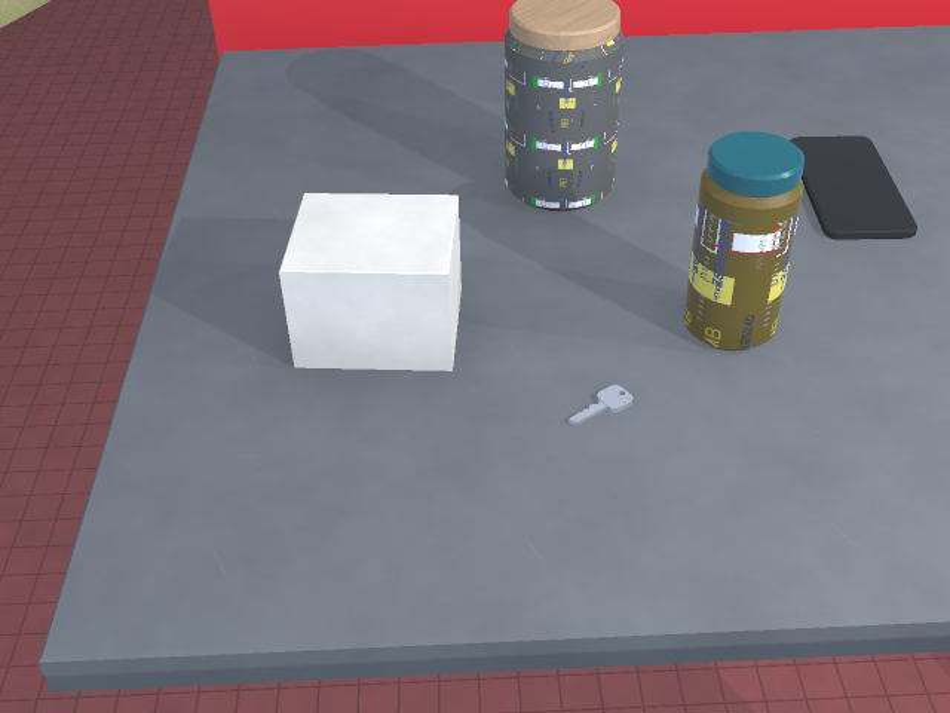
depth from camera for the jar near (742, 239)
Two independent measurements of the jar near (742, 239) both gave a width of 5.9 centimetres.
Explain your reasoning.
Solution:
True size = 5.9 cm (as stated)
Opposite edges: (693, 232), (790, 248)
Size in the image = sqrt((790 - 693)**2 + (248 - 232)**2) = 98 px
Focal length ~ 1130 px
Distance = focal length * true size / size in the image = 1130 * 5.9 / 98 = 68.0 cm
